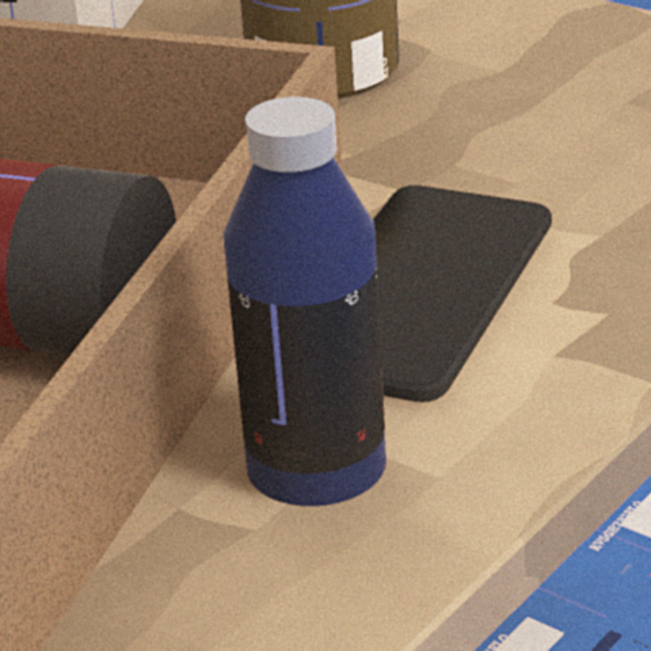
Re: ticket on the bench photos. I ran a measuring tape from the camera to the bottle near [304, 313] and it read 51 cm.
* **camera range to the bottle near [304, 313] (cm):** 51
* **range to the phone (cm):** 63.5
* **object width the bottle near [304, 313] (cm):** 4.1
